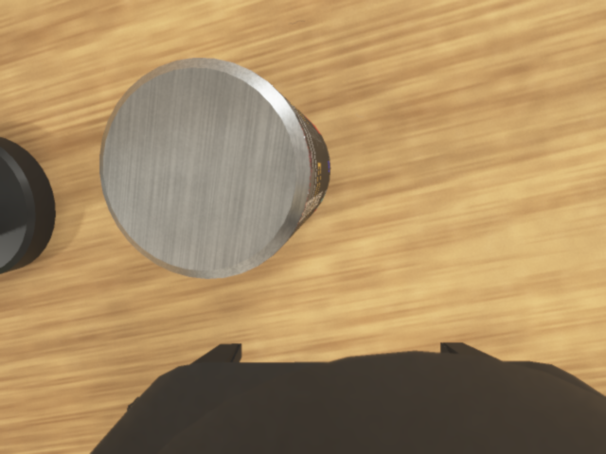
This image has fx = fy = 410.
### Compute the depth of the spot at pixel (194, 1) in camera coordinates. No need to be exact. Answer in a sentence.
The camera is separated from the spot at pixel (194, 1) by 9 in.

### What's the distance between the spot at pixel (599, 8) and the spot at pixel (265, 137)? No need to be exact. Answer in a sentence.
In the real scene, the spot at pixel (599, 8) and the spot at pixel (265, 137) are separated by 8 in, point to point.

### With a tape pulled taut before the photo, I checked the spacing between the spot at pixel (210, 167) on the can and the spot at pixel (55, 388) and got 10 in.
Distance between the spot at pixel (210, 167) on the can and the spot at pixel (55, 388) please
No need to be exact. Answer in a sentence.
Between the spot at pixel (210, 167) on the can and the spot at pixel (55, 388), the distance is 10 in.

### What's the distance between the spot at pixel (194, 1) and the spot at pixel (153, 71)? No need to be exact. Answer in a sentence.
The direct distance between the spot at pixel (194, 1) and the spot at pixel (153, 71) works out to 5 in.

